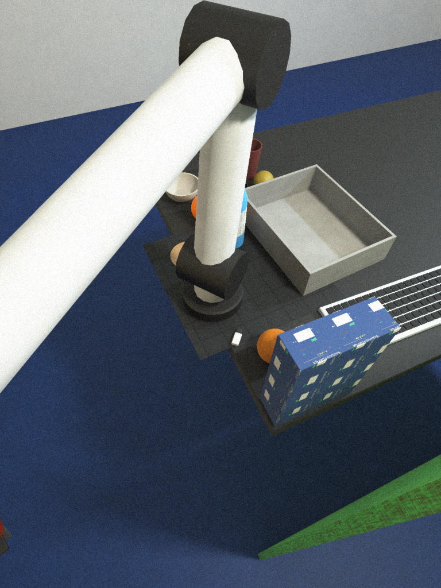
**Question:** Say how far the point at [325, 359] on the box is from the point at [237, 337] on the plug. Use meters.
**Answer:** 0.302 m

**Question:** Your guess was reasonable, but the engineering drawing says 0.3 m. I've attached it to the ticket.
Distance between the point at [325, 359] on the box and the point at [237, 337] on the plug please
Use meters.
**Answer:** 0.3 m

